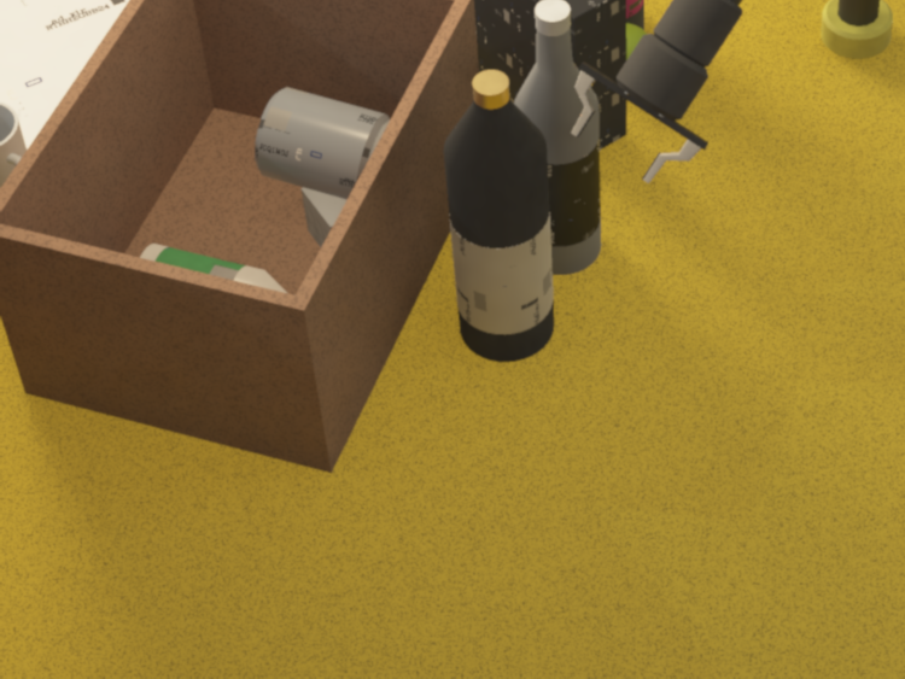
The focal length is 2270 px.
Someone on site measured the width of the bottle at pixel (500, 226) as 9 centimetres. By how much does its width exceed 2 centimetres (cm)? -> Going by the figure you gave, it's 7 centimetres.
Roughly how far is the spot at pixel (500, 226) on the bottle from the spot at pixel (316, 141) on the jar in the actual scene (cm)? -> I get 24 centimetres.
